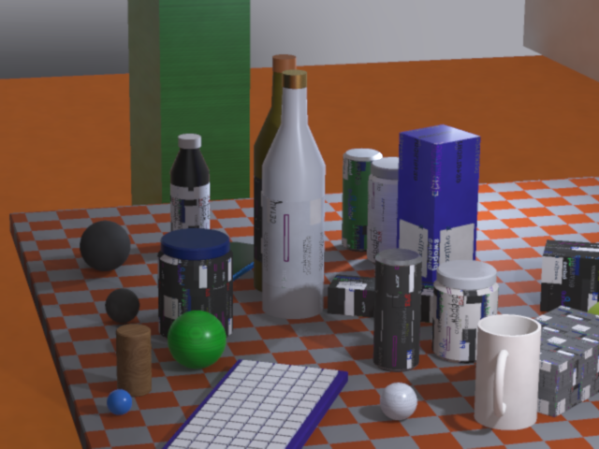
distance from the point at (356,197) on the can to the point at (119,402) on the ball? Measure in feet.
2.1
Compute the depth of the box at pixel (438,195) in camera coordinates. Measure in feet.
7.5
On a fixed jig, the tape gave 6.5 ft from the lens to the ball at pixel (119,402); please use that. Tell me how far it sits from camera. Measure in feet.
6.5
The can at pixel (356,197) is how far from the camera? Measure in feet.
8.2
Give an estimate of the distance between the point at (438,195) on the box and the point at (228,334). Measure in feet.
1
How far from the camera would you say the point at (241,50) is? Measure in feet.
10.9
